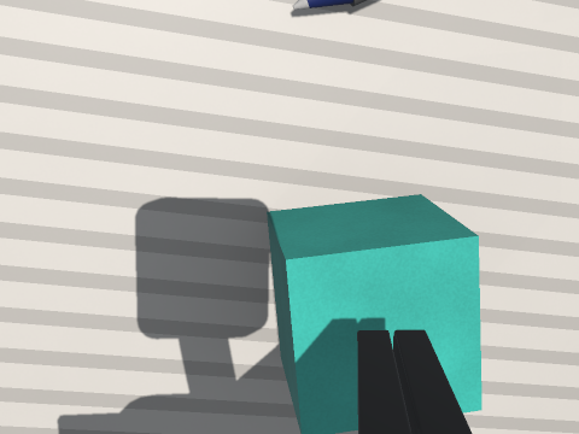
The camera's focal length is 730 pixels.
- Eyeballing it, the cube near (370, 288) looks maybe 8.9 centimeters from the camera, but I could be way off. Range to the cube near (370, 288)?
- 18.3 centimeters
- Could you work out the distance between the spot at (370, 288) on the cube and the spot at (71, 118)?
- 9.9 centimeters
